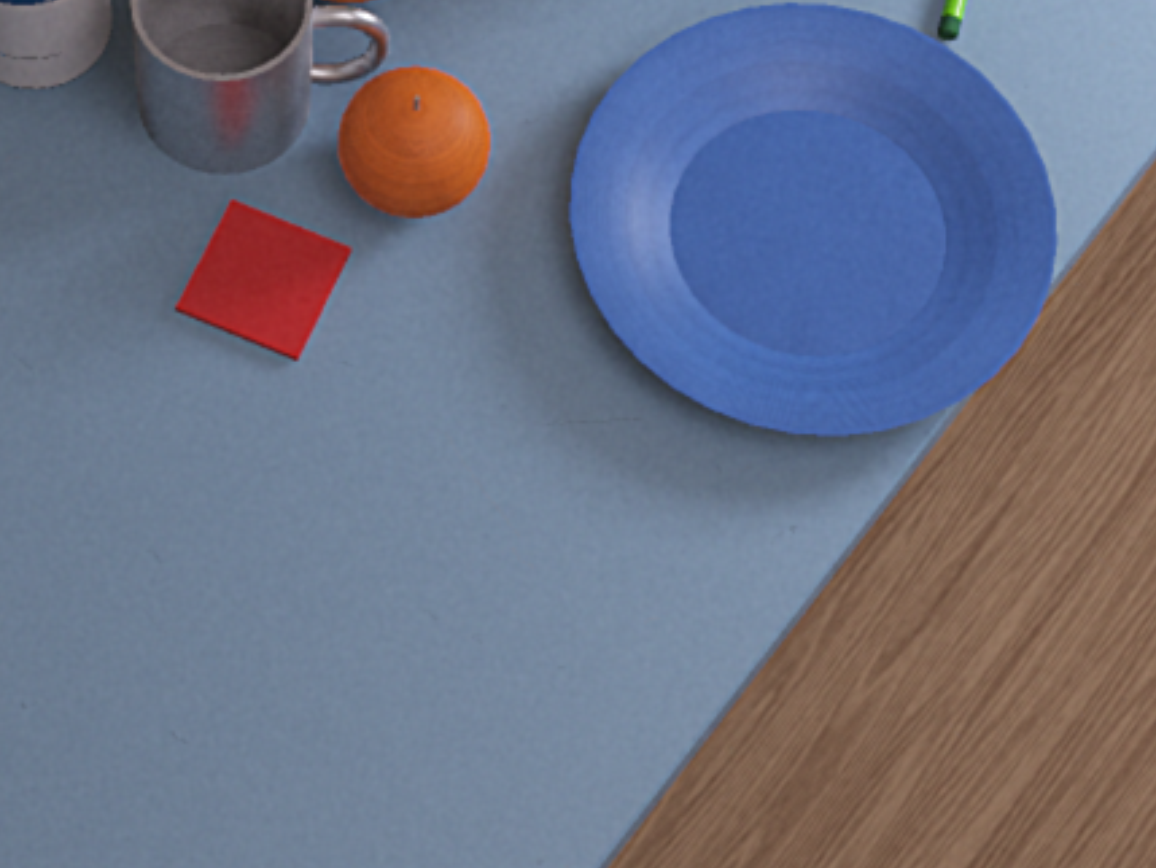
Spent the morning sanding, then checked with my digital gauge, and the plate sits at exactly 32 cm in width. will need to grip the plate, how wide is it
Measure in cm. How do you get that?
Actual size = 32.0 cm (from the question)
No estimate is needed, so the answer is 32.0 cm.
